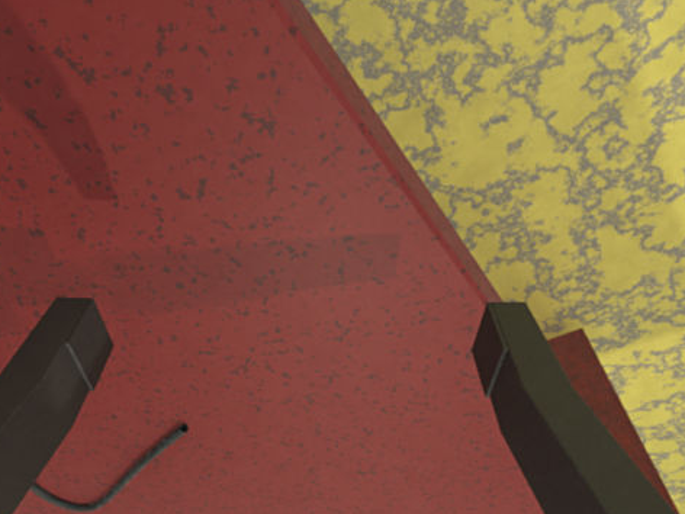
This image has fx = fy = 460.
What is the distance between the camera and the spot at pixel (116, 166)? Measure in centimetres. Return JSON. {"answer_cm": 14.1}
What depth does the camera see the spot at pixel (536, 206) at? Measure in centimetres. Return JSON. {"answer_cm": 126}
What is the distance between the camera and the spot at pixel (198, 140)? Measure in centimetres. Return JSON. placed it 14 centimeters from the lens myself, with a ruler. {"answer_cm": 14}
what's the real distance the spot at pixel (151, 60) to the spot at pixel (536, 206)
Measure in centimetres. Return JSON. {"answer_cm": 131.3}
